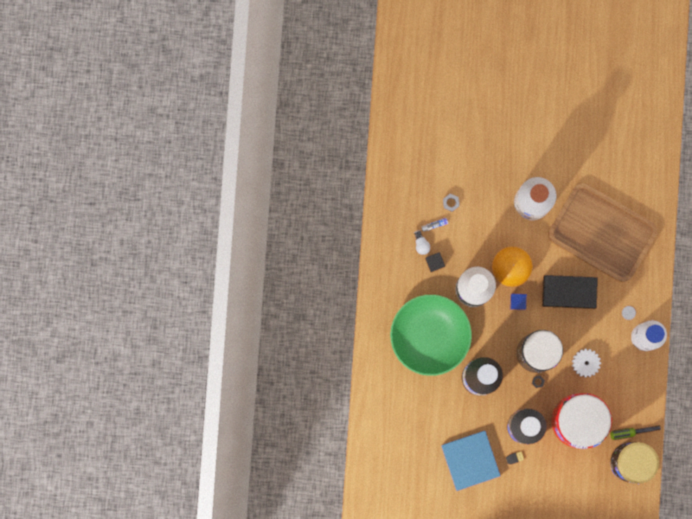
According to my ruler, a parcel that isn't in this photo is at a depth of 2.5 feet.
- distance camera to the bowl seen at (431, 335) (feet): 12.9
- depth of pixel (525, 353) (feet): 12.4
